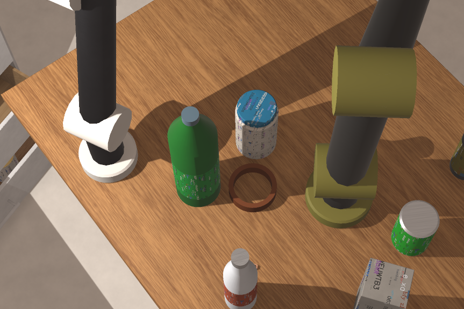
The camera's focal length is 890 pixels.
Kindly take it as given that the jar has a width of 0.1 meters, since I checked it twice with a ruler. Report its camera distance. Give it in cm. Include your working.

True size ~ 10.0 cm (from the question)
Endpoints: (235, 124), (277, 124)
Size in pixels = 277 - 235 = 42 px
Distance = focal length * true size / size in pixels = 890 * 10.0 / 42 = 211.9 cm
